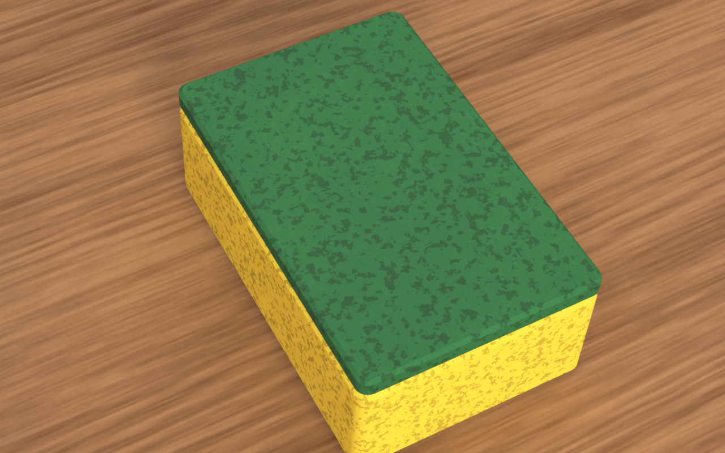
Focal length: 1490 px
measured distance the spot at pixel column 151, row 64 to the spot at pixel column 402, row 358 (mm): 150
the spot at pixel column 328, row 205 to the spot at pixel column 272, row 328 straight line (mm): 41
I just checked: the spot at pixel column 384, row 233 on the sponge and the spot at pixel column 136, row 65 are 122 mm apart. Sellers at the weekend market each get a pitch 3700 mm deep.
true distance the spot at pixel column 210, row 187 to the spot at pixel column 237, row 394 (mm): 55
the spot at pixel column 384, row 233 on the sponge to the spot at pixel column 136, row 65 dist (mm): 122
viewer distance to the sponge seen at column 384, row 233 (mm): 359
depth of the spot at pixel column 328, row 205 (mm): 364
